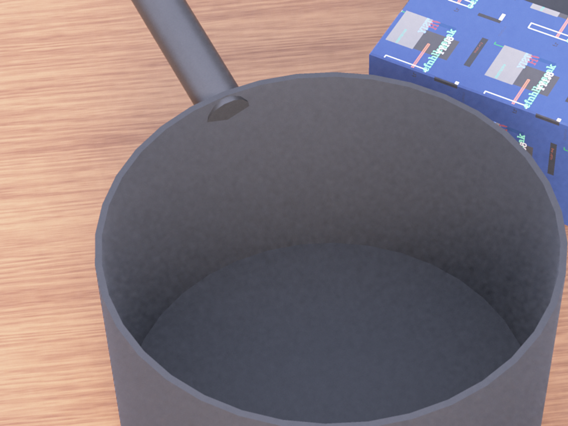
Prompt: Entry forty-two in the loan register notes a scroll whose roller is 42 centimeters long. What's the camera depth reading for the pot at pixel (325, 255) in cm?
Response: Roughly 108.4 centimeters.

